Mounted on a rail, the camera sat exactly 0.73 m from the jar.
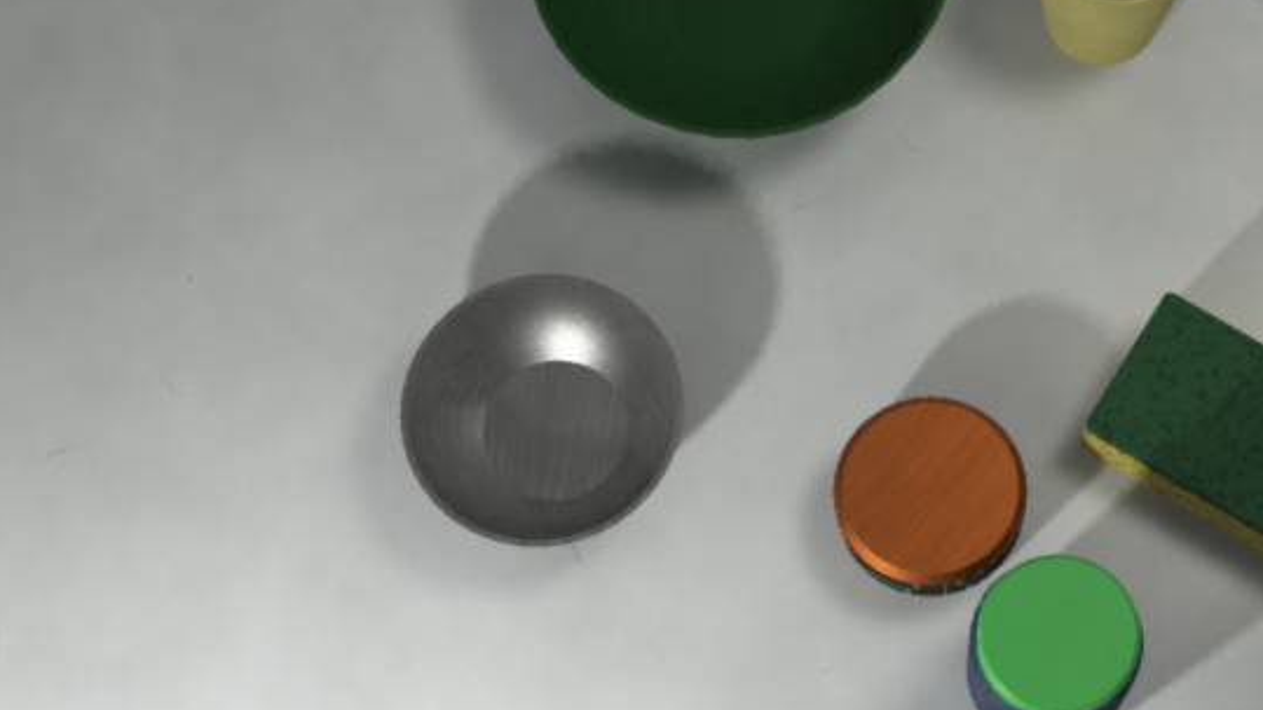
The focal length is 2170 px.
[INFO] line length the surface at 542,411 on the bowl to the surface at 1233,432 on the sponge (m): 0.264
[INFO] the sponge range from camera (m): 0.804
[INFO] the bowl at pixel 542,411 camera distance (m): 0.833
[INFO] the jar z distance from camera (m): 0.73
